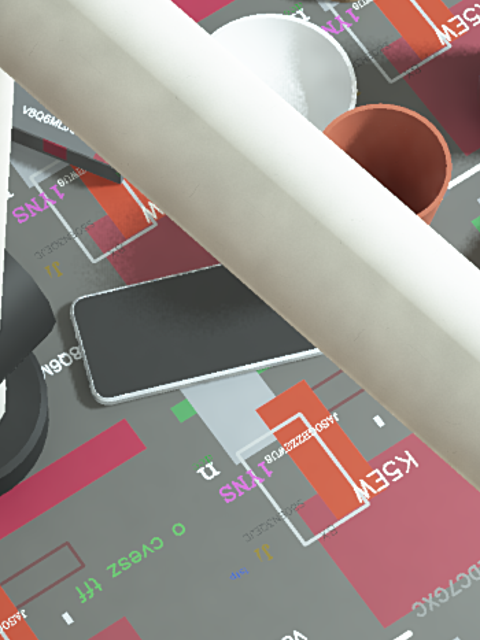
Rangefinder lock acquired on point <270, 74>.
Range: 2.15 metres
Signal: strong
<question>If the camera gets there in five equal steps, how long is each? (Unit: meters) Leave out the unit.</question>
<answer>0.43</answer>
